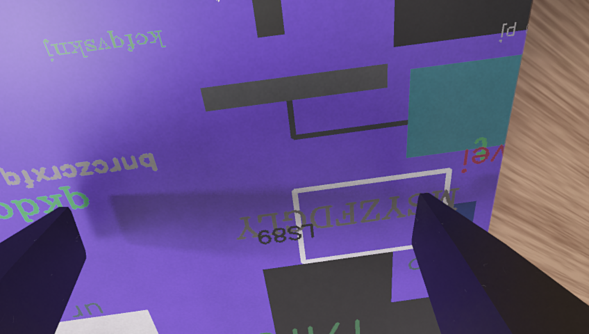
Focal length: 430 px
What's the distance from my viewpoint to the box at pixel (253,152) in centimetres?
Close to 11.2cm.
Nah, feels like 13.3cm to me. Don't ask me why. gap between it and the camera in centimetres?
Close to 11.2cm.
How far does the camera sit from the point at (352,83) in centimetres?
Around 10.4cm.
